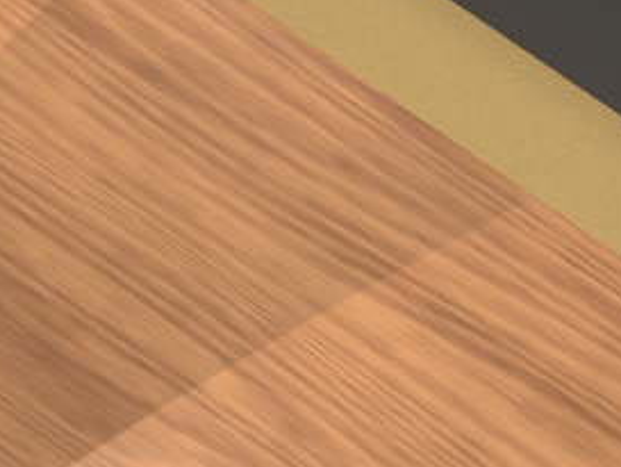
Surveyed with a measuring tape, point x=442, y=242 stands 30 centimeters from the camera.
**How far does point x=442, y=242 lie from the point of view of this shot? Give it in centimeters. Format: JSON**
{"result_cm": 30}

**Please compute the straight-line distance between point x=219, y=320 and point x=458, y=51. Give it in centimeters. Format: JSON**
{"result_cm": 78}

